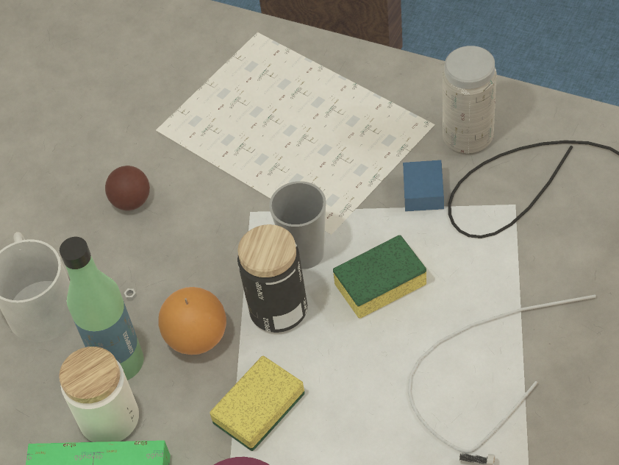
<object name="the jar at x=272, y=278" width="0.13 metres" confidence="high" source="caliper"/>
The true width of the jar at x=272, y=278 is 0.13 metres.
